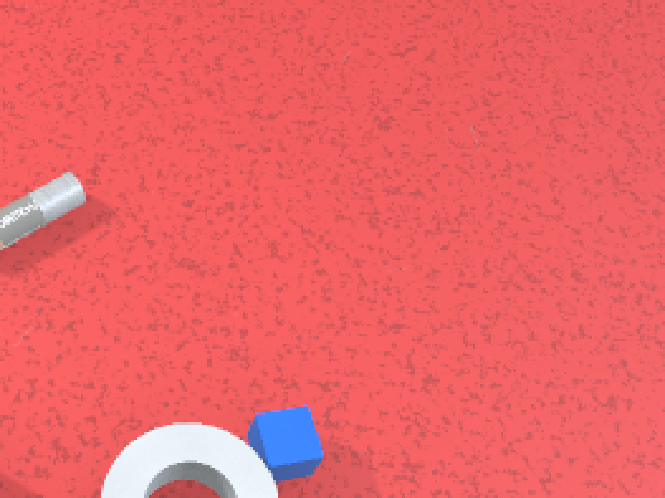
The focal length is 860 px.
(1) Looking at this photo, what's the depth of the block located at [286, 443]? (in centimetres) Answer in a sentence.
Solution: I'd estimate 29.8 cm.
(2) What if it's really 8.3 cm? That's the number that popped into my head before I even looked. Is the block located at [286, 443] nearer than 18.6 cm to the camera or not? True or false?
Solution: False.
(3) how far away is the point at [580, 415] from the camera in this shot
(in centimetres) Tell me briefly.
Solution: Somewhere near 35.8 cm.
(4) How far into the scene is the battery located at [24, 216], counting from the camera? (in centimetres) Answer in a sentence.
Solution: I'd say 33.1 cm.
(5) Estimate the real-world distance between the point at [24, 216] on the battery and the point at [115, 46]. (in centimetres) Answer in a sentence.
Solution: They're about 11.7 cm apart.
